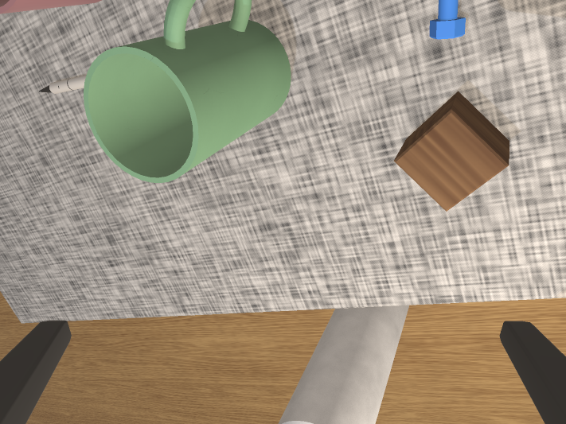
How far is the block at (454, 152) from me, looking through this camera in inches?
9.5 inches
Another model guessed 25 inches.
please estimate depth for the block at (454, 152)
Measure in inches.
9.5 inches
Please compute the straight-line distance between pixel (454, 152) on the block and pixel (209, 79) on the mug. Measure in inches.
5.1 inches
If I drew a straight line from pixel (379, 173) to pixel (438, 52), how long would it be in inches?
3.3 inches
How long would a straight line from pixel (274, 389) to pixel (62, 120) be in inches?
53.9 inches
